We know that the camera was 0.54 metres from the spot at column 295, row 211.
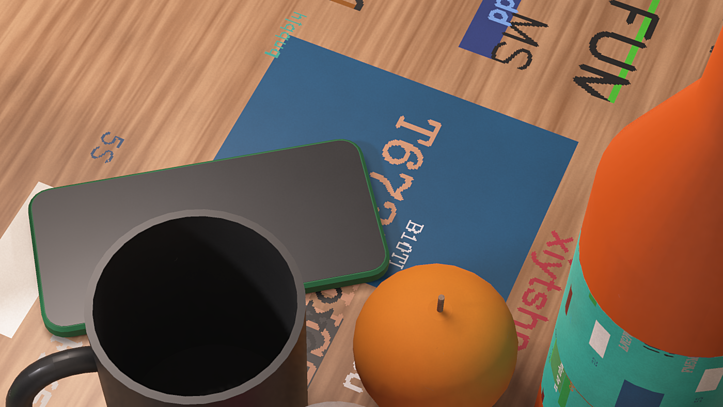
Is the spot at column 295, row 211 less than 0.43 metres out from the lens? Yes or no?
no
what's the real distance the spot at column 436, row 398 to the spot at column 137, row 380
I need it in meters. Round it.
approx. 0.1 metres
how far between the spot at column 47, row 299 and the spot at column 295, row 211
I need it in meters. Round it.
approx. 0.09 metres
